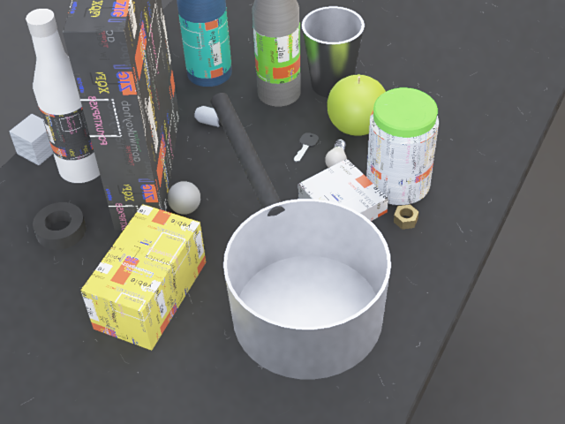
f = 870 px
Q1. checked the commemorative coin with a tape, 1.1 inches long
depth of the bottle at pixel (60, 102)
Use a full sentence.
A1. The z-distance from the camera to the bottle at pixel (60, 102) is 39.7 inches.

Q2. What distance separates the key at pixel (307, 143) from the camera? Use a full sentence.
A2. Relative to the camera, the key at pixel (307, 143) sits at a depth of 44.8 inches.

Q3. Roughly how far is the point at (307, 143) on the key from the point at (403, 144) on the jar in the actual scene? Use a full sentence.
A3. The distance from the point at (307, 143) on the key to the point at (403, 144) on the jar is 7.3 inches.

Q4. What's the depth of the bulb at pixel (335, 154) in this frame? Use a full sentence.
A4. Measured from the camera, the bulb at pixel (335, 154) is 43 inches away.

